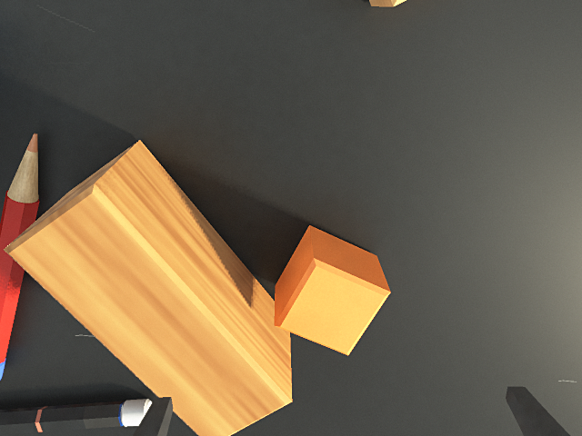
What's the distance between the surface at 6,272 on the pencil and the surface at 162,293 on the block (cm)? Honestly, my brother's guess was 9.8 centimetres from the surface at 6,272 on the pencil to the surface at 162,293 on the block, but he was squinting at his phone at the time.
about 7.2 centimetres
